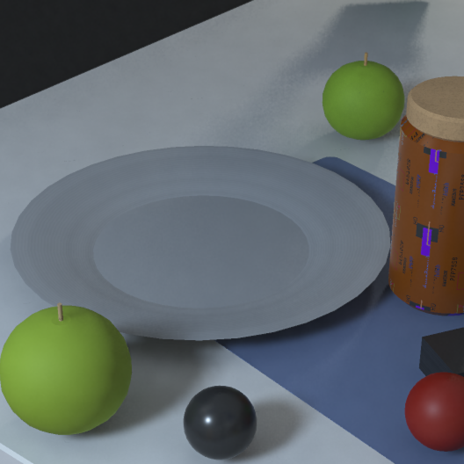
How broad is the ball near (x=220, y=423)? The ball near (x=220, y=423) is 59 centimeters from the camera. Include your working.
Distance ≈ 59.0 cm (from the question)
Edges: (183, 423), (256, 423)
Apparent span = 256 − 183 = 73 px
Focal length ≈ 1230 px
Physical span = distance × apparent span / focal length = 59.0 × 73 / 1230 = 3.5 cm
